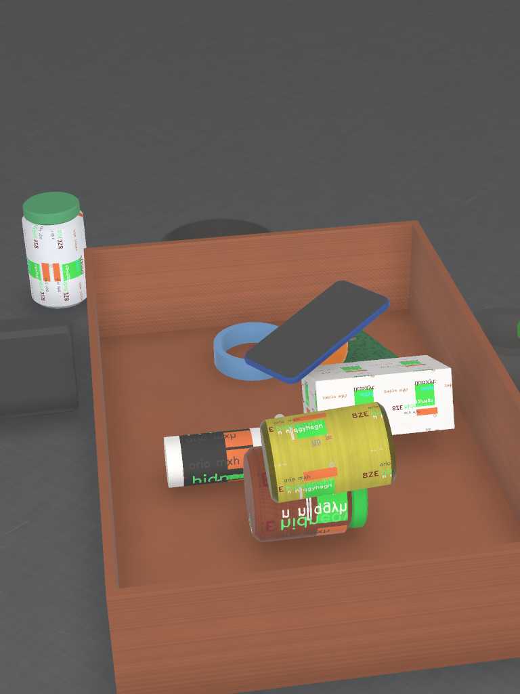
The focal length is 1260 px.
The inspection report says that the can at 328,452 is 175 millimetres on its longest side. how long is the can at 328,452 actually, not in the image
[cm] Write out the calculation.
Real span = 17.5 cm (given)
Answer: 17.5 cm
